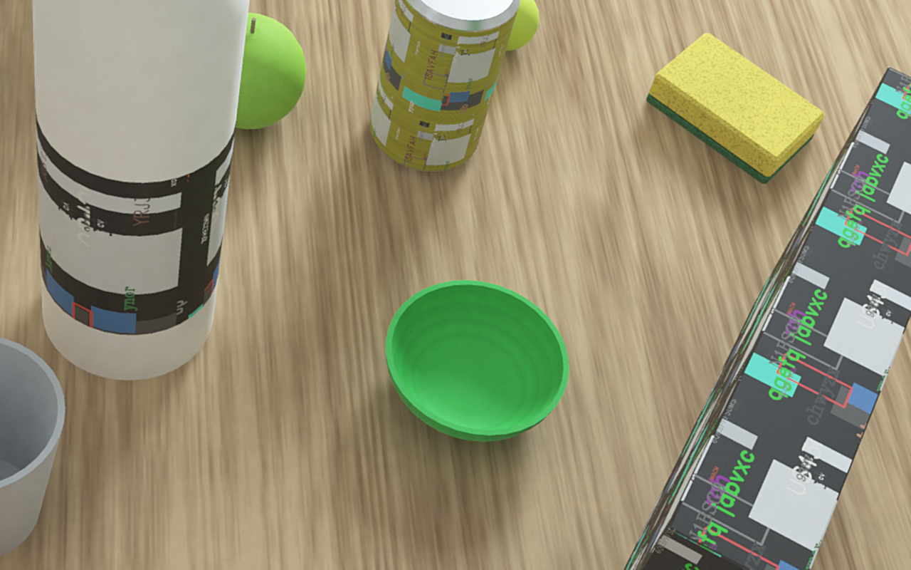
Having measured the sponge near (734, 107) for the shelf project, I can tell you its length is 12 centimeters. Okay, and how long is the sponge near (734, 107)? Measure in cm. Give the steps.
Actual size ≈ 12.0 cm (your figure)
There's nothing to calculate: the length is 12.0 cm.
